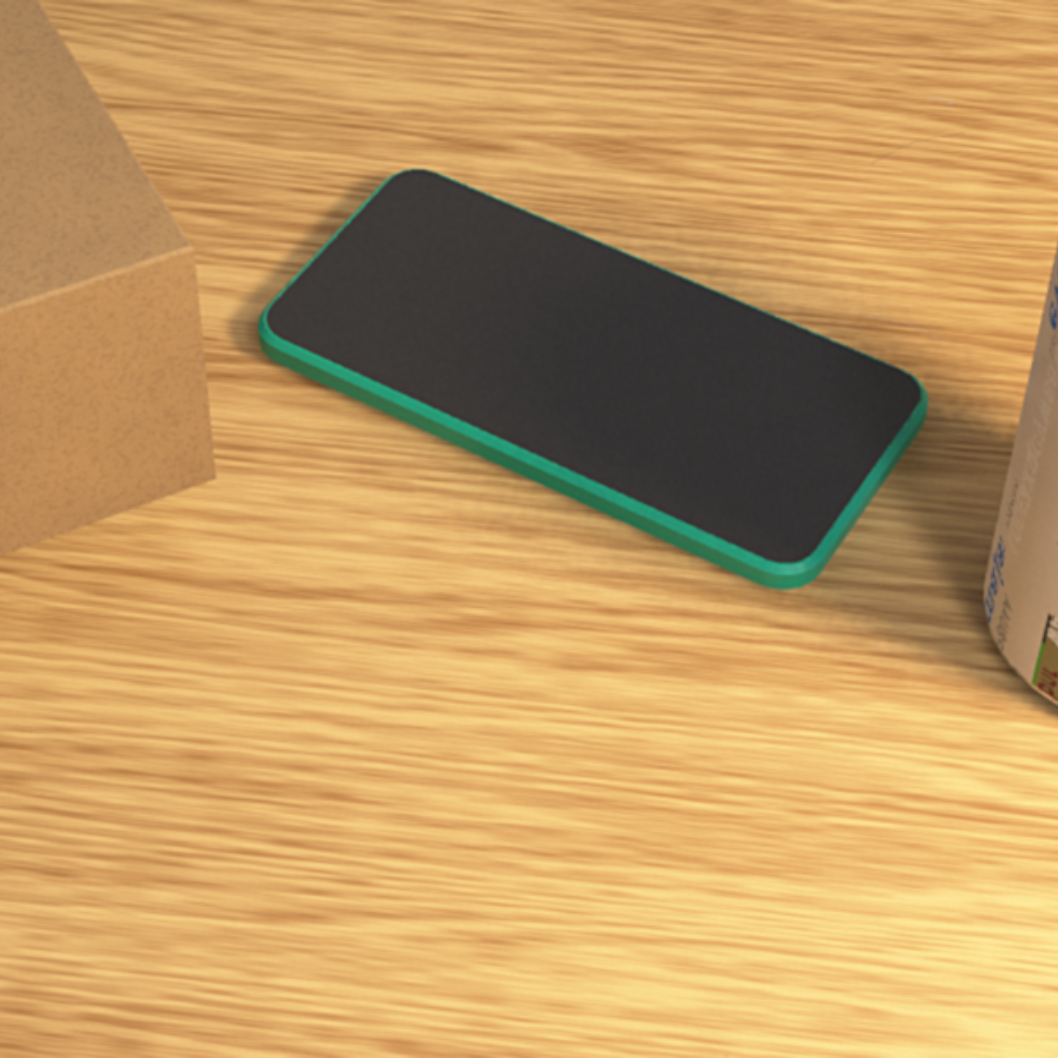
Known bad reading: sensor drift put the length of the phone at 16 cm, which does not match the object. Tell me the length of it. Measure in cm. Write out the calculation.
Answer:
Depth ≈ 66.5 cm
Edge pixels: (324, 245), (873, 496)
Size in pixels = sqrt((873 - 324)^2 + (496 - 245)^2) = 604 px
Focal length ≈ 2880 px
True size = depth * size in pixels / focal length = 66.5 * 604 / 2880 = 13.9 cm
